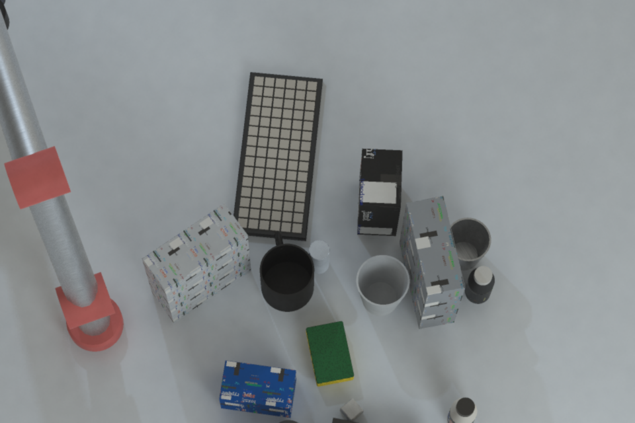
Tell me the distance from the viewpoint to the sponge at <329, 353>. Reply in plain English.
Around 10 feet.

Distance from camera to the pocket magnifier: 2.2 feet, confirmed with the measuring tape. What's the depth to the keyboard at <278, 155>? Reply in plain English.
I'd estimate 10.4 feet.

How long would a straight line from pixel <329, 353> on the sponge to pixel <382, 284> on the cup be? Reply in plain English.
The distance is about 0.5 feet.

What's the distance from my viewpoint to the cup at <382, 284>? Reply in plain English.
It's about 10.2 feet away.

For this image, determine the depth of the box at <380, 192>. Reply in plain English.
Looks like 9.8 feet.

